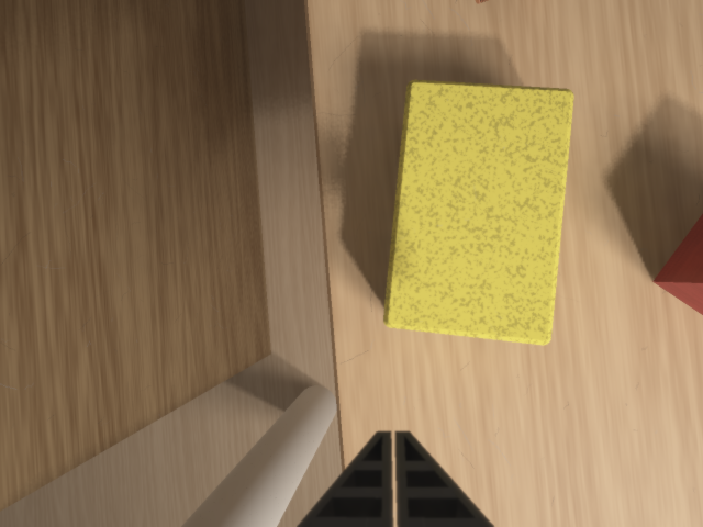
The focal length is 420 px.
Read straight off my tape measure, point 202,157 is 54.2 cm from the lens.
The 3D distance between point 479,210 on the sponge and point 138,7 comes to 46.7 cm.
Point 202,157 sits 54.2 cm from the camera.
